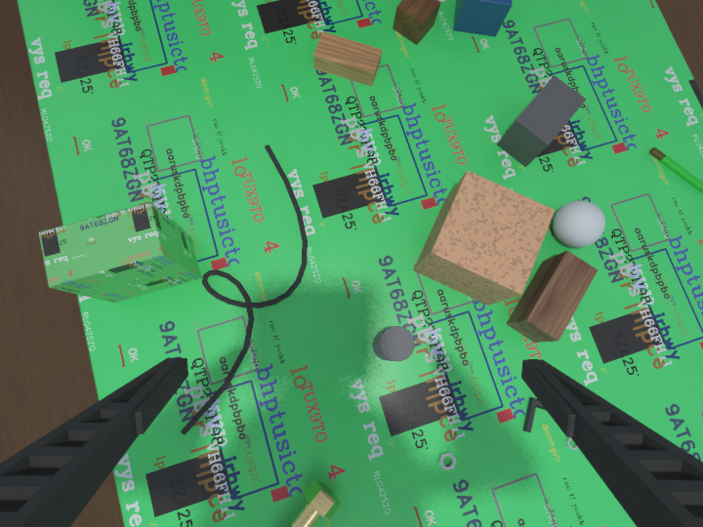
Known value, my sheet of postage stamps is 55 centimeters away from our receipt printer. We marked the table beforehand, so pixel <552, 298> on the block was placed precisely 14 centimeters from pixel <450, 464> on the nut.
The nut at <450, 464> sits 33.1 centimeters from the camera.
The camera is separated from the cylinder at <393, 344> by 29.7 centimeters.
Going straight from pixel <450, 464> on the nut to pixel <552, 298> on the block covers 14 centimeters.
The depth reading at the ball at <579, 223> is 33.9 centimeters.
